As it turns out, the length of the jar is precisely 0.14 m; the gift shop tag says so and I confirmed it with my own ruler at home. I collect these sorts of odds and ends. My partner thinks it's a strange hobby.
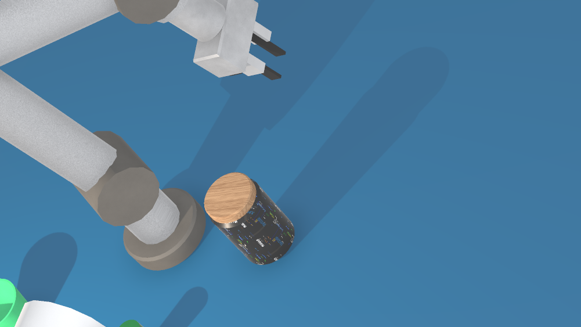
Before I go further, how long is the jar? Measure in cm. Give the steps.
Actual span = 14.0 cm (as stated)
There's nothing to calculate: the length is 14.0 cm.
